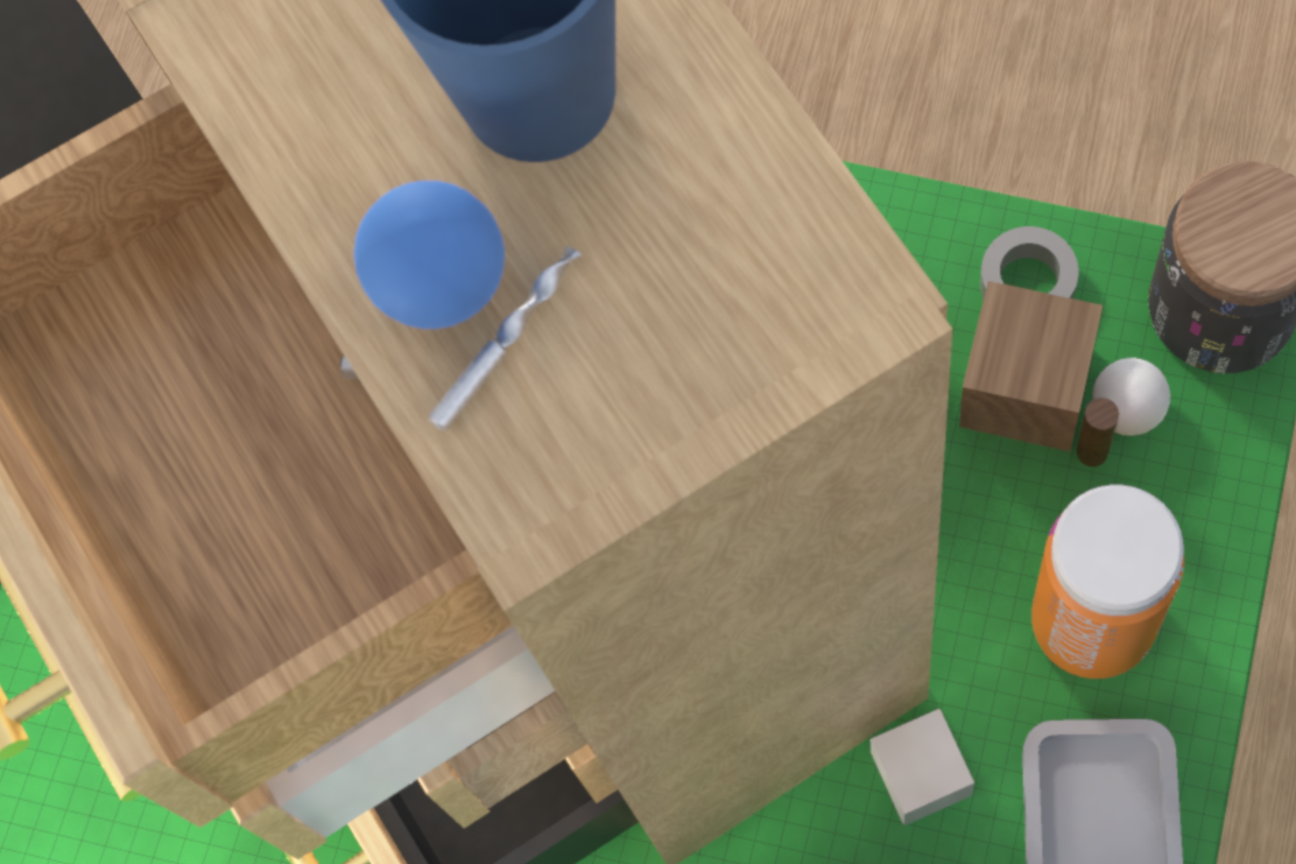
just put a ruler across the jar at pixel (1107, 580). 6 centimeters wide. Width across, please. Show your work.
True size = 6.0 cm, as given
No estimate is needed, so the answer is 6.0 cm.
